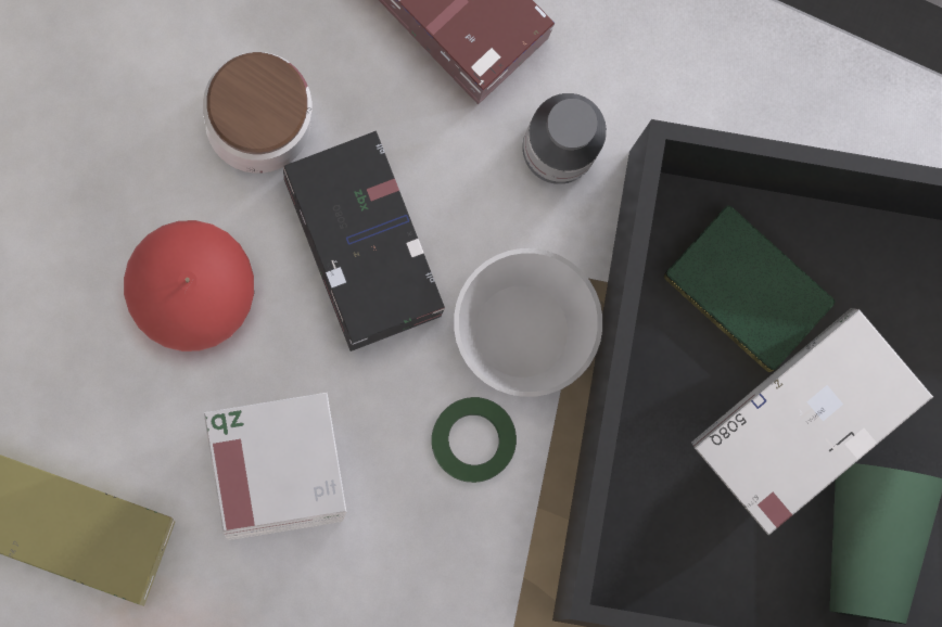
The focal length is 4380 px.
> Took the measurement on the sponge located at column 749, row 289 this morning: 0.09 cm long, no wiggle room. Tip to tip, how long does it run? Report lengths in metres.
It looks closer to 0.09 m, so I'd double-check that 0.09 cm.
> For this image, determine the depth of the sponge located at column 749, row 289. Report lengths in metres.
The sponge located at column 749, row 289 sits about 2.73 m away.
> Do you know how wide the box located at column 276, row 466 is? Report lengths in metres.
Roughly 0.07 m.
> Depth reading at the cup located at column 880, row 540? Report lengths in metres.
Estimated at 2.68 m.
